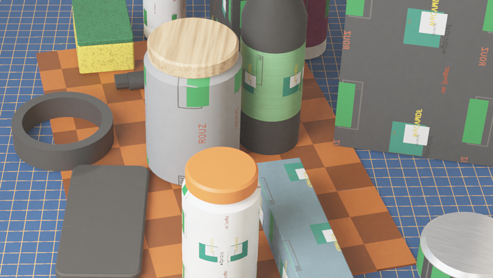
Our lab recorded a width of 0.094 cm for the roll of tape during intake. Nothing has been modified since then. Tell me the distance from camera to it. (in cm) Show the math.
0.094 cm can't be right, so I'll go by the picture.
Real size ≈ 9.4 cm
Edges: (12, 135), (113, 126)
Apparent size = sqrt((113 - 12)^2 + (135 - 126)^2) = 101 px
Focal length ≈ 1110 px
Depth = focal length * real size / apparent size = 1110 * 9.4 / 101 = 103.3 cm
